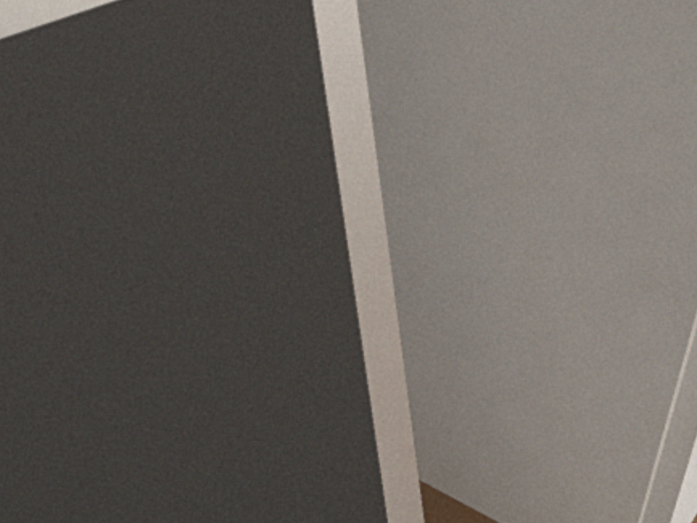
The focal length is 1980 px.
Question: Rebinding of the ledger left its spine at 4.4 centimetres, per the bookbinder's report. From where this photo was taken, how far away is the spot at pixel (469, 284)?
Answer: 45.3 centimetres

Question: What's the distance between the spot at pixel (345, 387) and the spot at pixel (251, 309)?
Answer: 3.3 centimetres

